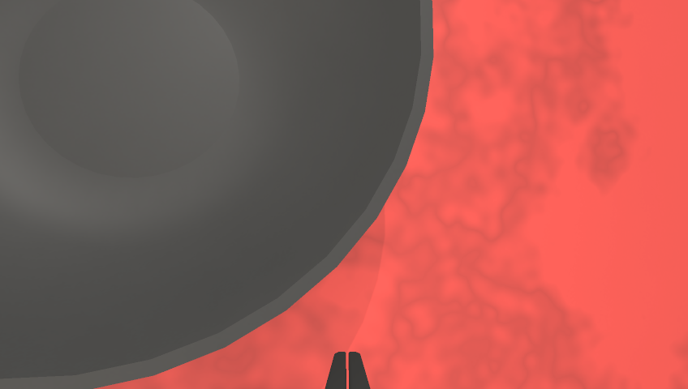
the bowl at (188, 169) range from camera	126 millimetres
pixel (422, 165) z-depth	145 millimetres
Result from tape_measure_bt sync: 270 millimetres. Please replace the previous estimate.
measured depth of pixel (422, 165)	270 millimetres
